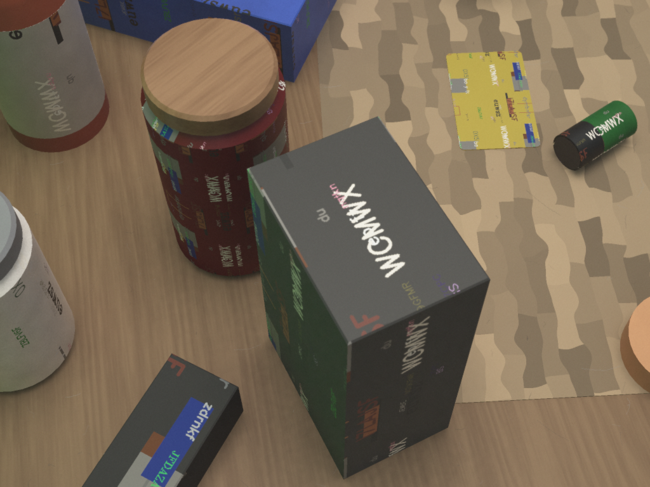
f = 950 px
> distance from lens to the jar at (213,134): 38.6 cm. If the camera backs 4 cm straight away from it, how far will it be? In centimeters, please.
42.6 cm
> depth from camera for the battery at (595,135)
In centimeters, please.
about 50.5 cm
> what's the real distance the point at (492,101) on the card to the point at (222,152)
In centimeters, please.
about 20.9 cm
